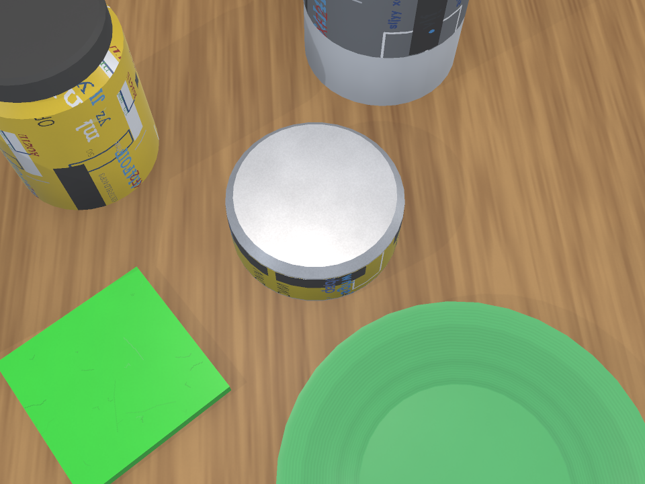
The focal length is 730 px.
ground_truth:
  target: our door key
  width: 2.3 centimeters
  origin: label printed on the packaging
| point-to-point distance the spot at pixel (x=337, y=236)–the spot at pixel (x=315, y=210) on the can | 1.7 centimeters. |
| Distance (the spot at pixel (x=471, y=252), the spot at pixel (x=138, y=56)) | 22 centimeters. |
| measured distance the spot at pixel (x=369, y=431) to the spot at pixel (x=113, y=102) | 18.4 centimeters. |
